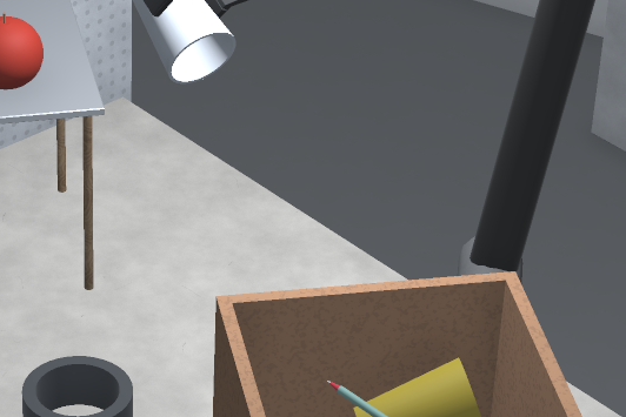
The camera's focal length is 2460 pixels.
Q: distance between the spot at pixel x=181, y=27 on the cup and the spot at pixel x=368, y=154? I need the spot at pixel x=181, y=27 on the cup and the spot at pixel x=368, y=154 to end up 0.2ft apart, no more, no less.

6.7ft

